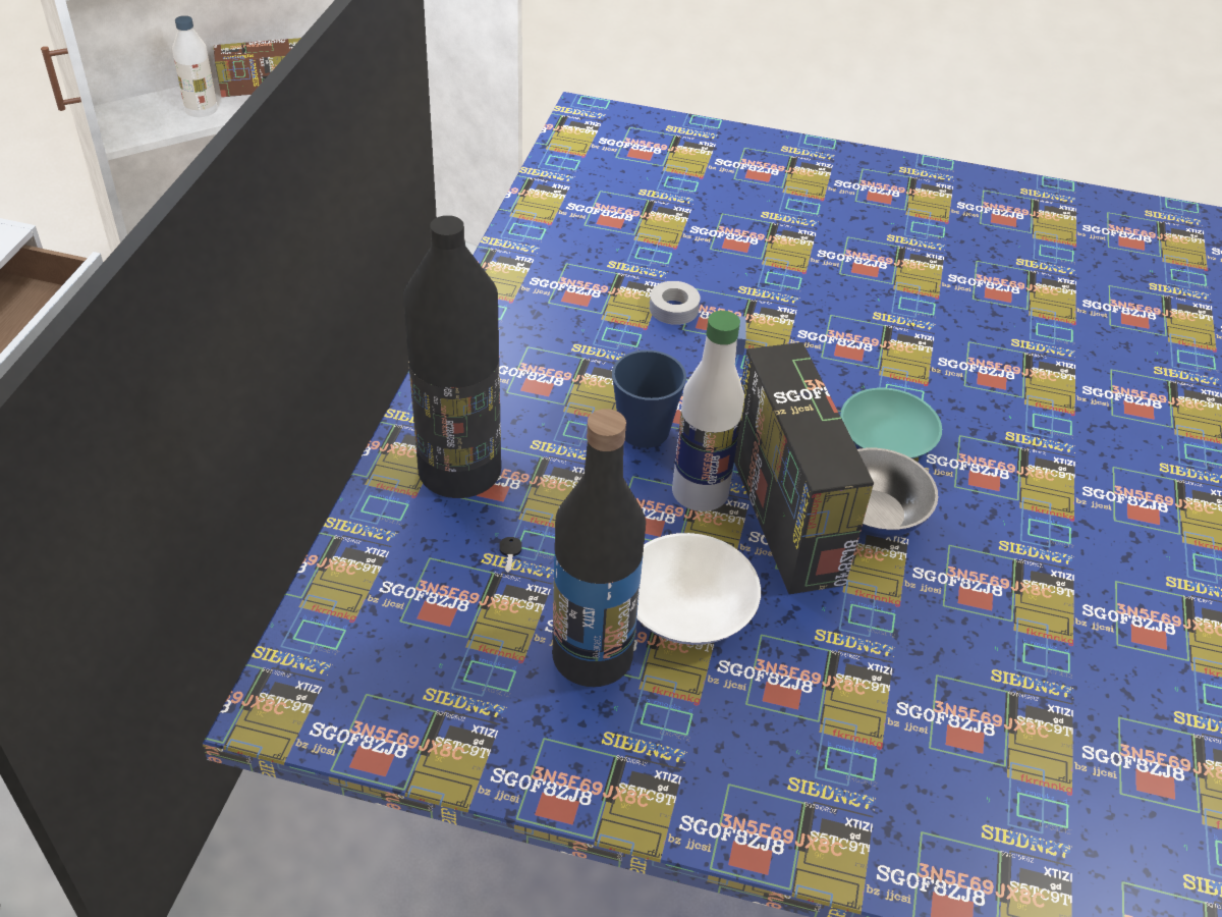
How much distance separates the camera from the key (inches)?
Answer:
Its depth is about 51.4 in.
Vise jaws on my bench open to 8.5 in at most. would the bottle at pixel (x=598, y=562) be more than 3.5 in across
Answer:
no
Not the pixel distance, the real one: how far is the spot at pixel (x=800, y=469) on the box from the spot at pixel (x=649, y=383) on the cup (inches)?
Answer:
Straight line: 11 in.
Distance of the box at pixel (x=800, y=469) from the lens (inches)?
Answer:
47.4 in from the camera.
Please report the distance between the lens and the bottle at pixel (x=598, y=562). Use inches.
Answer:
It's 42.3 in away.
